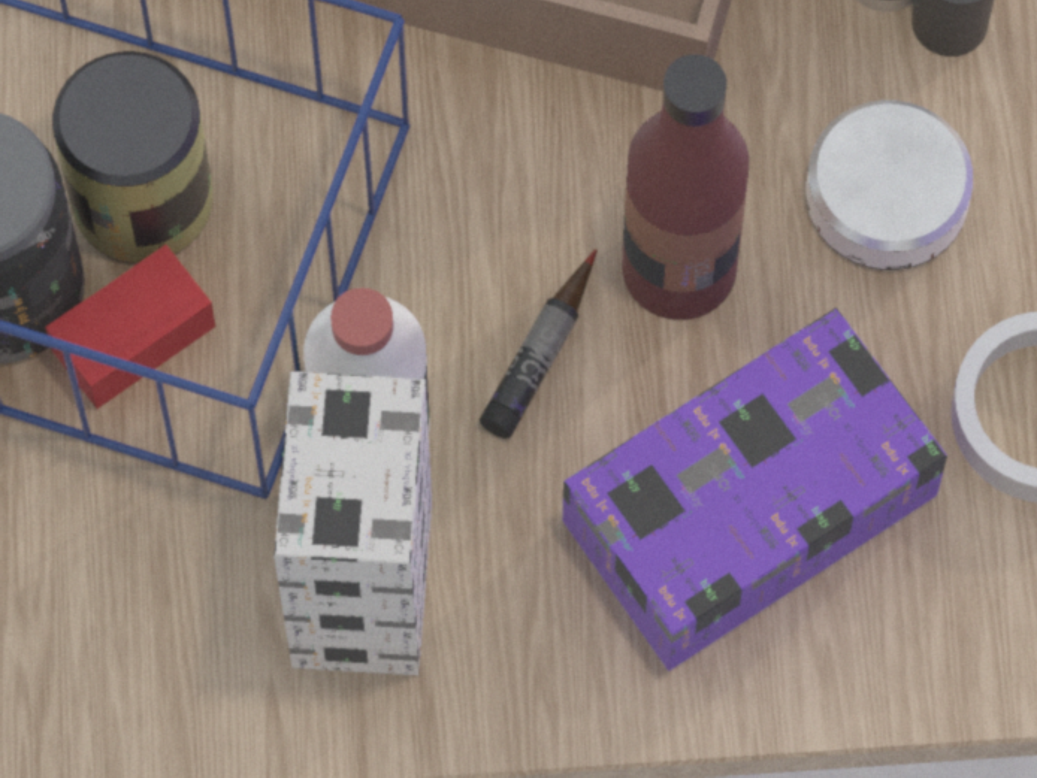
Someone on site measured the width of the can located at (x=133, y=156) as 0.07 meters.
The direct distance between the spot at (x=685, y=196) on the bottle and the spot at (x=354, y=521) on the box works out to 0.23 meters.
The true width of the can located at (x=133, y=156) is 0.07 meters.
